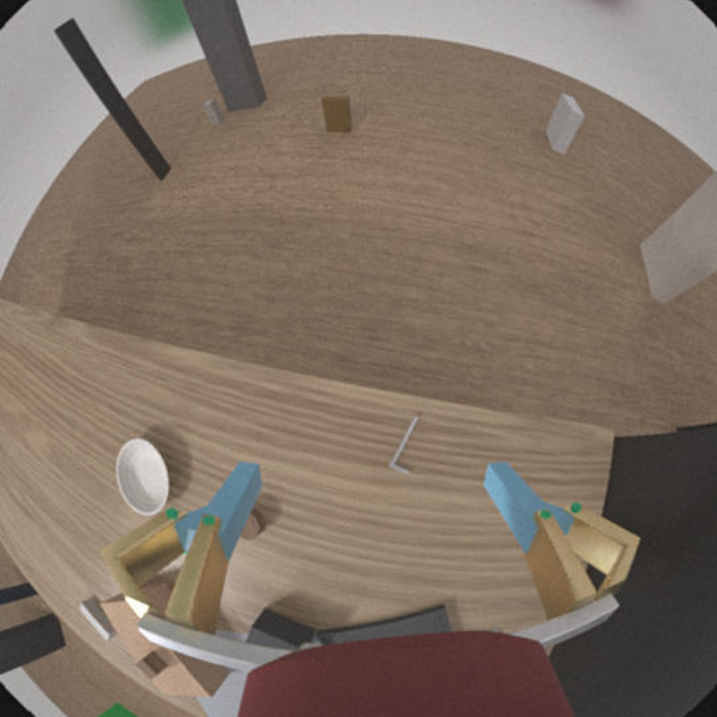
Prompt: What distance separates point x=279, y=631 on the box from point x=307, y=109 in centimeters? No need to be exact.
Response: Roughly 243 cm in a straight line.

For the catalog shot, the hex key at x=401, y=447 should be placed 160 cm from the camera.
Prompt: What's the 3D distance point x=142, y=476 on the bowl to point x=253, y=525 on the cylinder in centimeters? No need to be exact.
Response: approx 18 cm

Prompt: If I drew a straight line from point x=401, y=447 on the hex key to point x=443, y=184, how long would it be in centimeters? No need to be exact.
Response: Around 144 cm, point to point.

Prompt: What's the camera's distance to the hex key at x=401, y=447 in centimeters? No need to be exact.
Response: I'd say 29 cm.

